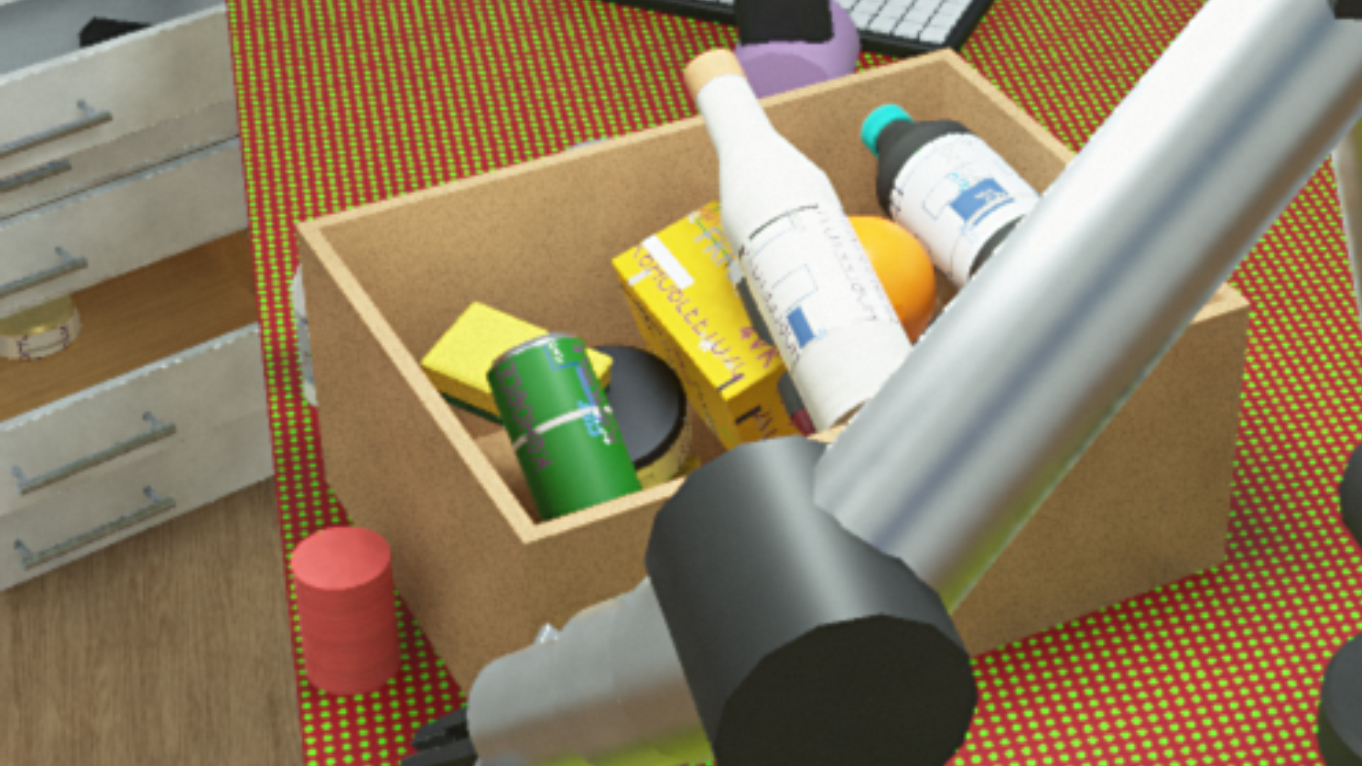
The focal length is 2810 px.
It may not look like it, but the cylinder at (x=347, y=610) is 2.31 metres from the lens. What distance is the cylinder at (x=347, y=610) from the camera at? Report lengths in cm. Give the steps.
Distance = 231.0 cm (your figure)
There's nothing to calculate: the depth is 231.0 cm.
